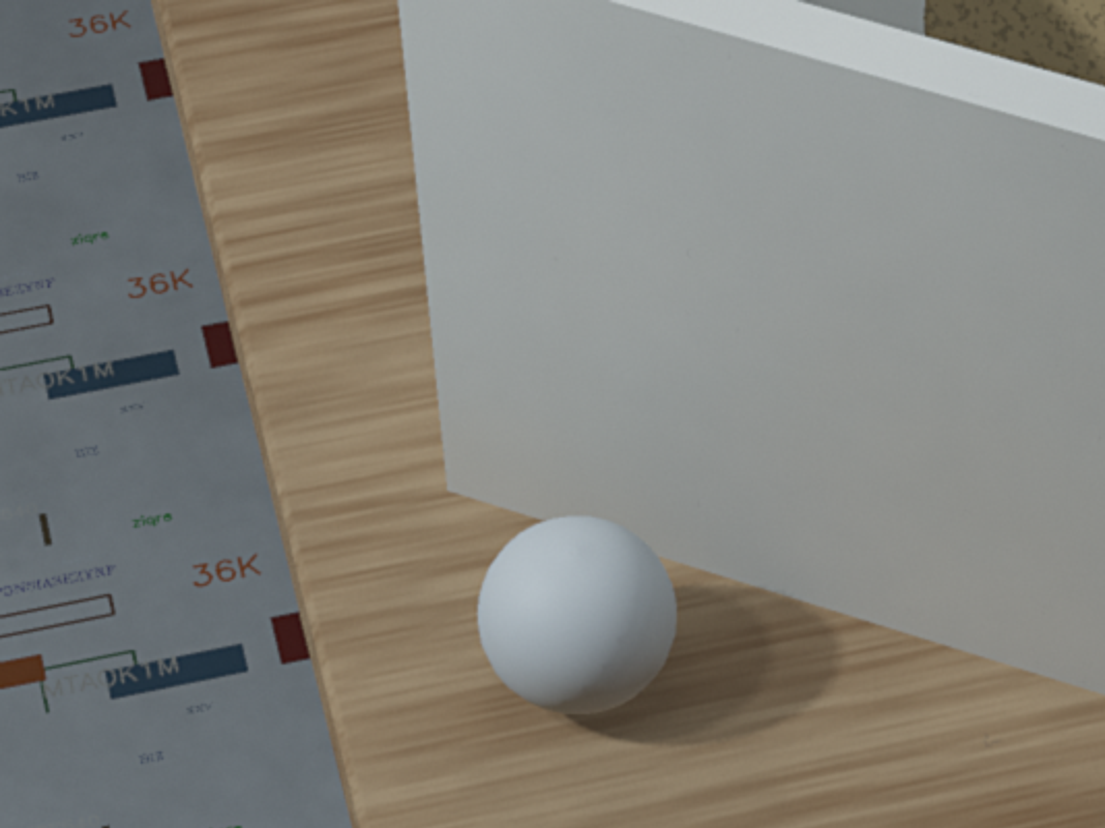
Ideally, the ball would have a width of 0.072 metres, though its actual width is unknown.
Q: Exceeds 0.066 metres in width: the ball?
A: no
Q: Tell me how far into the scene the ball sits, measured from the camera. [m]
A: 1.001 metres
